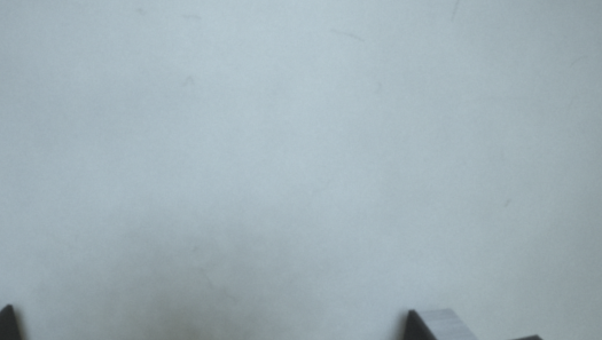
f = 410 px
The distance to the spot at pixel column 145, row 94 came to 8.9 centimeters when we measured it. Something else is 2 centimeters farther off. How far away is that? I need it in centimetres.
That would be 10.9 centimeters.

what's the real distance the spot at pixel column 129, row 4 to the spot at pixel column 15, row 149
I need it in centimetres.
The spot at pixel column 129, row 4 and the spot at pixel column 15, row 149 are 4.7 centimeters apart.

